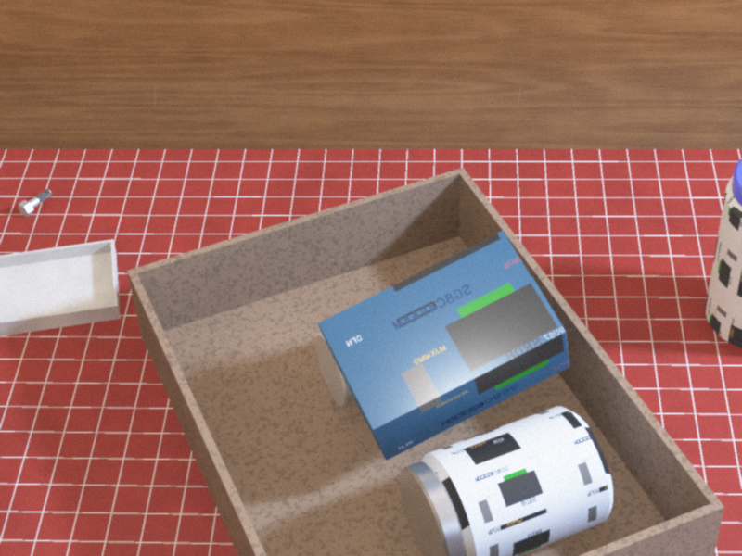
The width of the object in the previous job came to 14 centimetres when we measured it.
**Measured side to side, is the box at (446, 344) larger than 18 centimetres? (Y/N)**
N

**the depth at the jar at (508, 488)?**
96 centimetres

